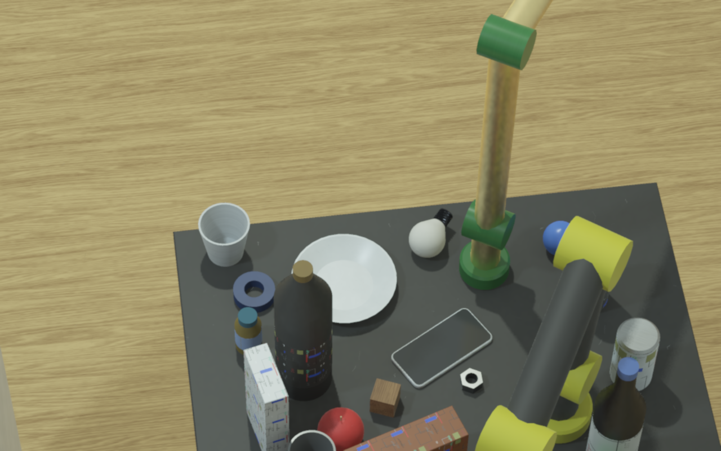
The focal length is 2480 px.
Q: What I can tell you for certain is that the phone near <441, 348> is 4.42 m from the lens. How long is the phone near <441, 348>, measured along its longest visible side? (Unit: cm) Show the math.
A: Depth = 442.0 cm (from the question)
Endpoints: (402, 373), (480, 322)
Apparent size = sqrt((480 - 402)**2 + (373 - 322)**2) = 93 px
Actual size = depth * apparent size / focal length = 442.0 * 93 / 2480 = 16.6 cm
